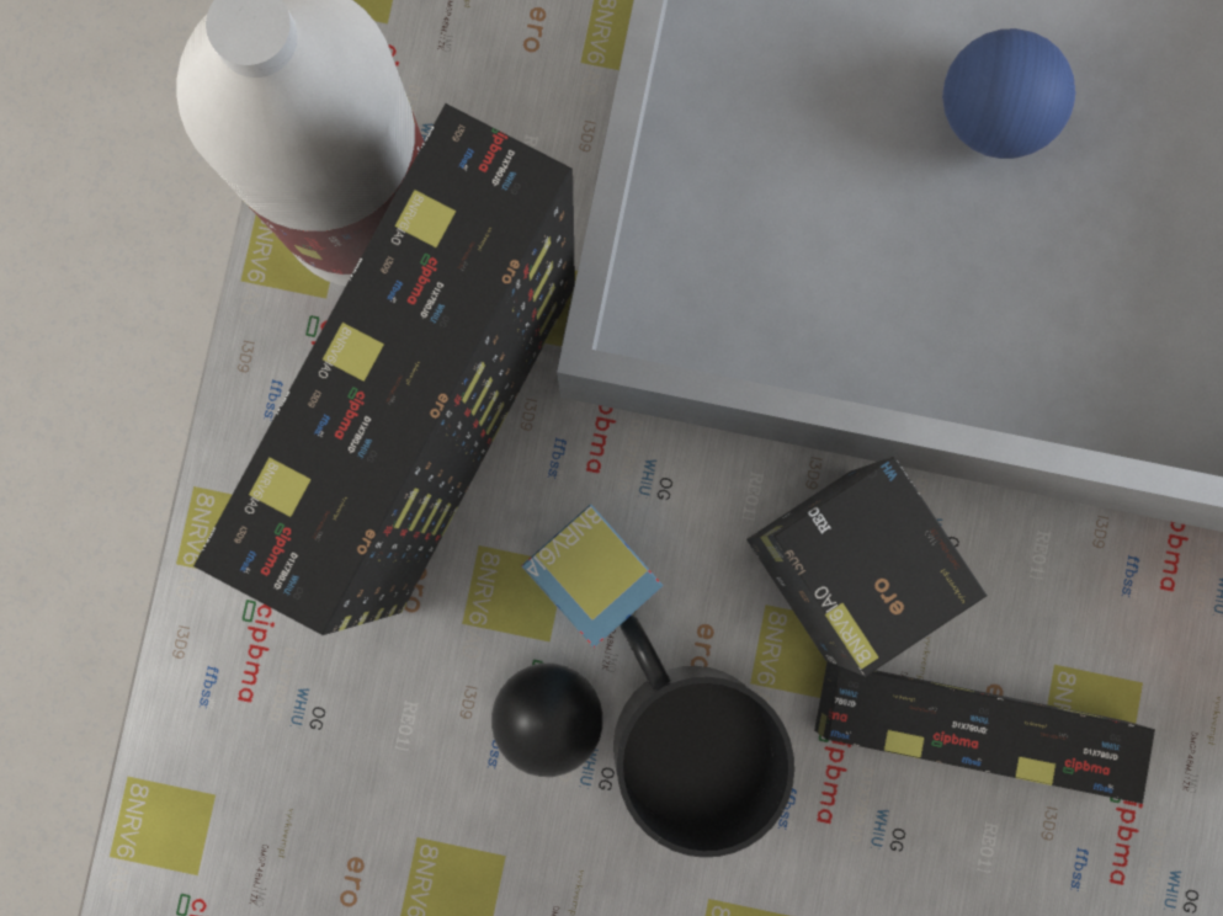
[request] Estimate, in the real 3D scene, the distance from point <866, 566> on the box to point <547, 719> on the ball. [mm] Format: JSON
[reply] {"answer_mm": 178}
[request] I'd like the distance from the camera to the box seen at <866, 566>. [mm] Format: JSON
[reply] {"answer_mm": 765}
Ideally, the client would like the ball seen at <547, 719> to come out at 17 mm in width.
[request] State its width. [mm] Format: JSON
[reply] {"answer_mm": 55}
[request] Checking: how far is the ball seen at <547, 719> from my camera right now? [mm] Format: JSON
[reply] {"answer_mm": 829}
